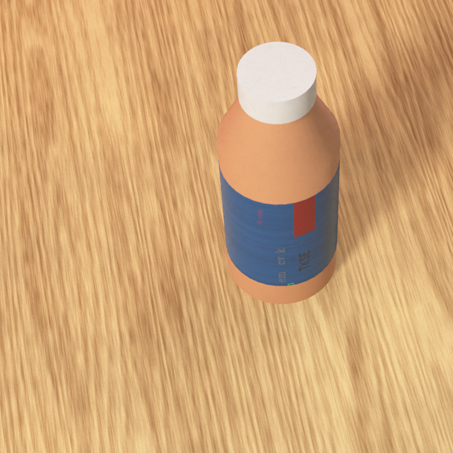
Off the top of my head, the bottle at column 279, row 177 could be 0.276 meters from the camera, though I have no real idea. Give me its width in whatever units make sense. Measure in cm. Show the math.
Depth ~ 53.0 cm
Opposite edges: (219, 172), (339, 172)
Size in pixels = 339 - 219 = 120 px
Focal length ~ 1310 px
True size = depth * size in pixels / focal length = 53.0 * 120 / 1310 = 4.9 cm
